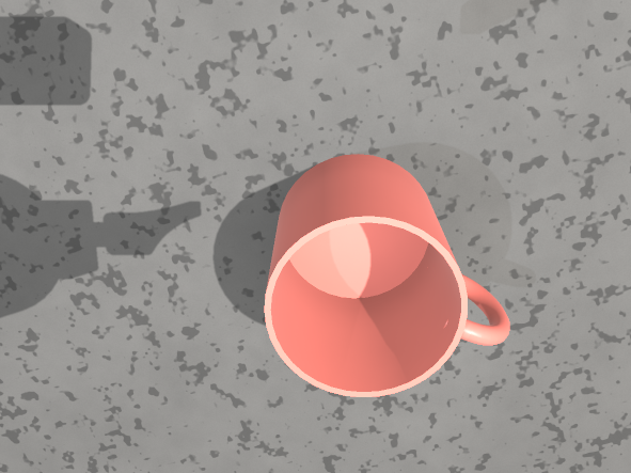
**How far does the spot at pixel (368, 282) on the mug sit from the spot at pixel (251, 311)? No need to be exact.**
8 centimetres

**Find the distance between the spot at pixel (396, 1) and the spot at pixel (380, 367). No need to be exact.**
19 centimetres

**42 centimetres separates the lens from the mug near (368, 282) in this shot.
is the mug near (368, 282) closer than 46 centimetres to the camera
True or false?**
true

